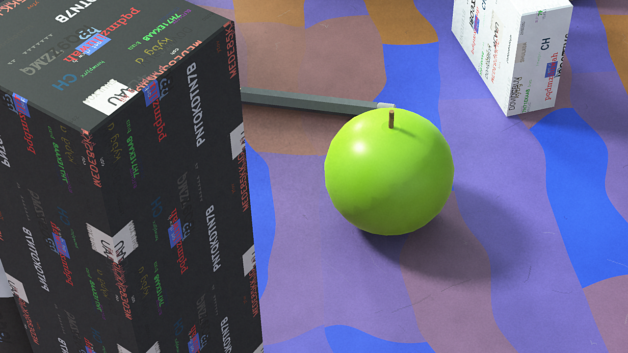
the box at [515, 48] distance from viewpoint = 56.4 centimeters.
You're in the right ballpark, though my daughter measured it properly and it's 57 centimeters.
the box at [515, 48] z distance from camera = 57 centimeters.
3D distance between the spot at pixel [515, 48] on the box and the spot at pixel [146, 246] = 29.1 centimeters.
